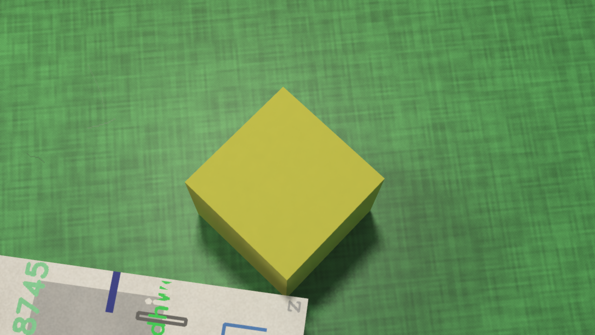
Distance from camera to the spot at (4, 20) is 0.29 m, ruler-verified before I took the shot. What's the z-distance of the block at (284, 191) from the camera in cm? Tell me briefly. Depth: 23.4 cm.
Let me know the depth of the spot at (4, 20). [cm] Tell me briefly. 29 cm.
